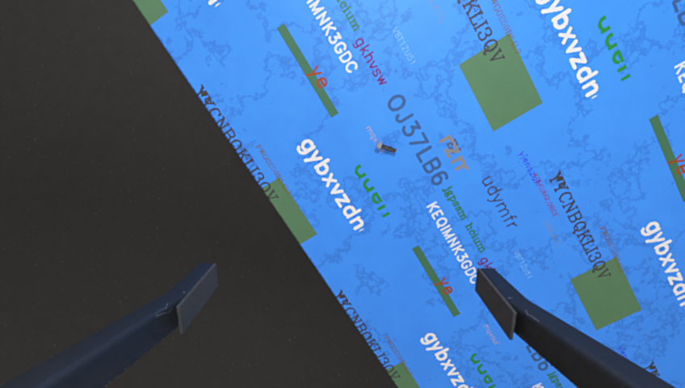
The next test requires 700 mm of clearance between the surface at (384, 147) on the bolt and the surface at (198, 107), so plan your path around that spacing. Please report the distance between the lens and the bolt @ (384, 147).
Roughly 385 mm from the viewpoint.

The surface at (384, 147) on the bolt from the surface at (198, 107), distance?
Roughly 1070 mm.

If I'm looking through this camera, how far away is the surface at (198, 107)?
I'd say 1247 mm.

